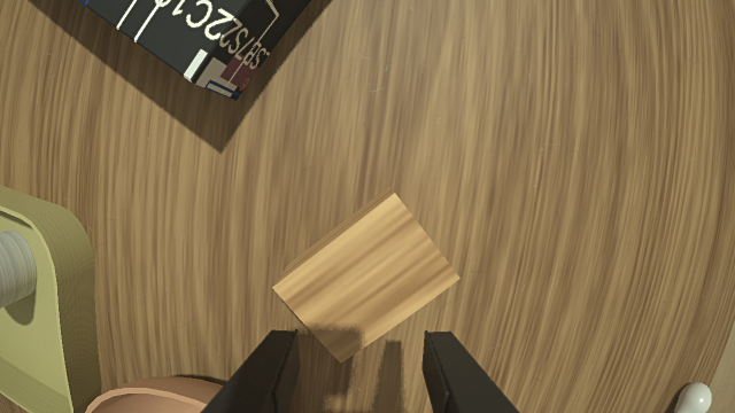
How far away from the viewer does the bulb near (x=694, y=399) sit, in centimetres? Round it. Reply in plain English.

Roughly 17 cm.

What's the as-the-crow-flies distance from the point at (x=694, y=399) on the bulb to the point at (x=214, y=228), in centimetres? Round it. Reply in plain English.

Around 32 cm, point to point.

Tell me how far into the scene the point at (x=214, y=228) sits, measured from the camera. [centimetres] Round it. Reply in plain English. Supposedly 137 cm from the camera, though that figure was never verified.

Around 17 cm.

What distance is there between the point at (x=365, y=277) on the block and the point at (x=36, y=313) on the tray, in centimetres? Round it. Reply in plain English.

Around 22 cm.

